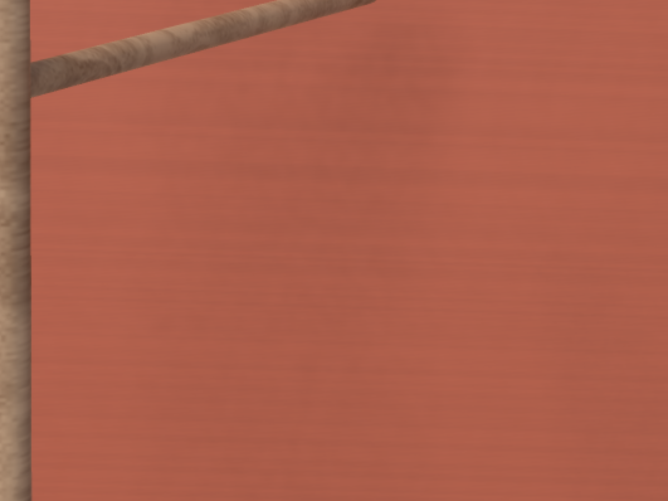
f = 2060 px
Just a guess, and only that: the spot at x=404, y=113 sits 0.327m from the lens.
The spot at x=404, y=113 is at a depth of 0.623m.
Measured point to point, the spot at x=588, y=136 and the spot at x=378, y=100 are 0.065m apart.
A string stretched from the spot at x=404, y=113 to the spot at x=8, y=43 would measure 0.238m.
